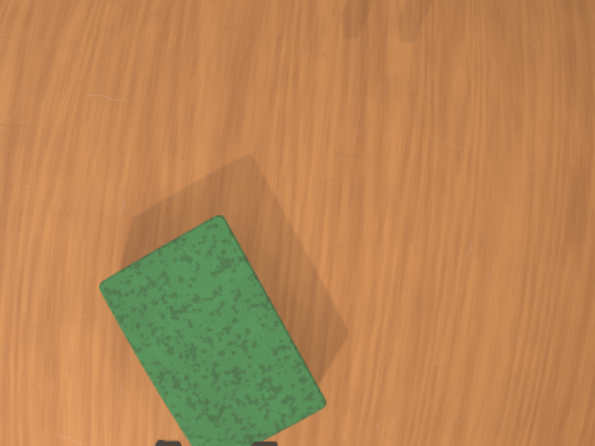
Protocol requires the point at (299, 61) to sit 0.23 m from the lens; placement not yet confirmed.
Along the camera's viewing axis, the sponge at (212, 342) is 0.223 m out.
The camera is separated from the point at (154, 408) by 0.249 m.
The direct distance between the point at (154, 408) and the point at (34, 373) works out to 0.079 m.
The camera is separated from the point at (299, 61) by 0.277 m.
